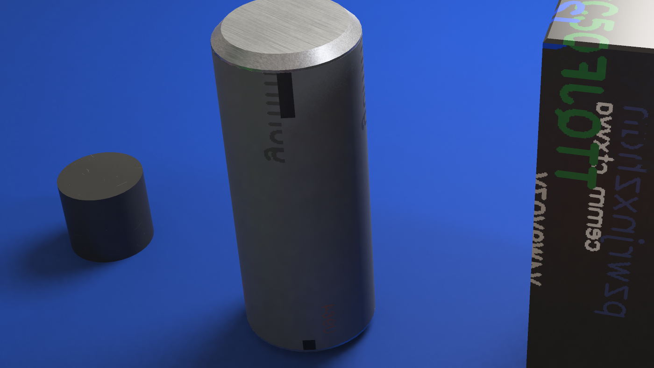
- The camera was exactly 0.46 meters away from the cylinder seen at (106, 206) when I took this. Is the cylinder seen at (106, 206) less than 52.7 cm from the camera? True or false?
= True.
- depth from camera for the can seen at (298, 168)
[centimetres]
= 37.3
